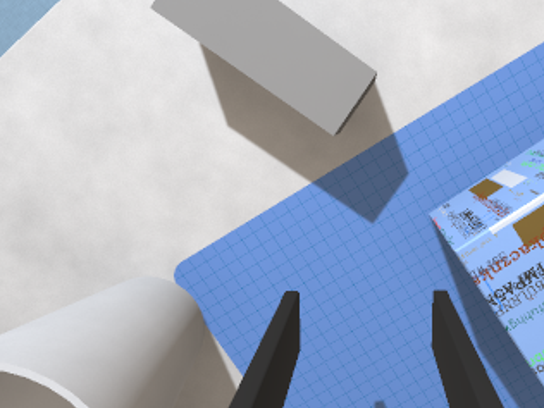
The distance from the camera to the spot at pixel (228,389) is 286 mm.
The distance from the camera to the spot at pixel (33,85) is 273 mm.
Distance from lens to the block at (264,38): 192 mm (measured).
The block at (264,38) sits 192 mm from the camera.
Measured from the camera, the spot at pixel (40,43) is 267 mm away.
